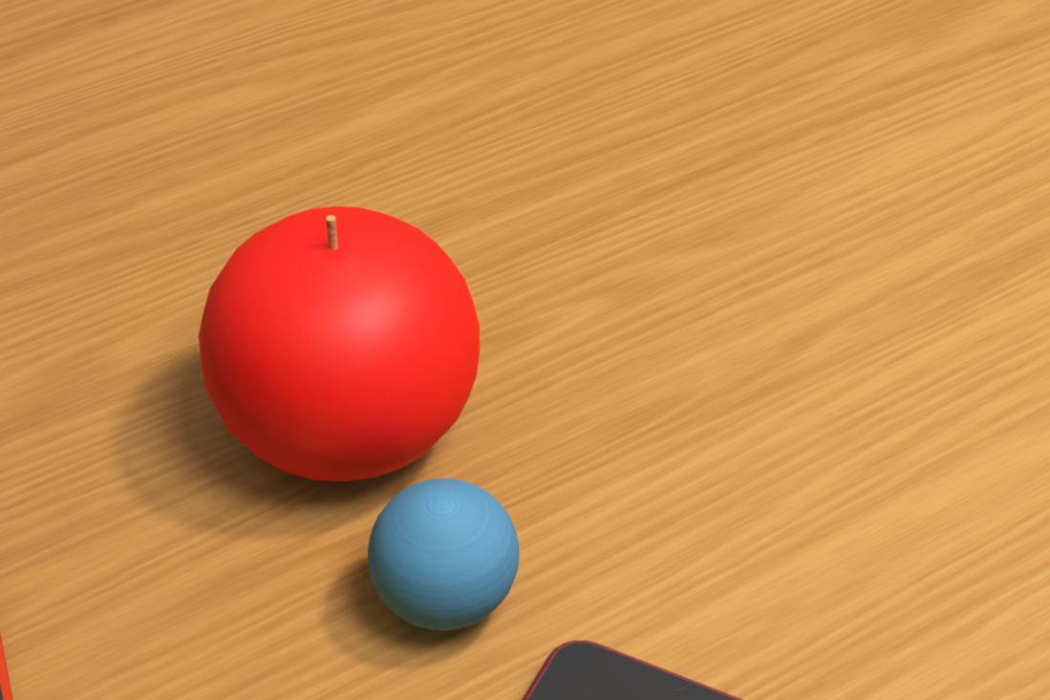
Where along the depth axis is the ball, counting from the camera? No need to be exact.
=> 0.53 m
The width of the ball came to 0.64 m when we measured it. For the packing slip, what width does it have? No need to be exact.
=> I think there's been a mix-up: it looks like 0.04 m, not 0.64 m.
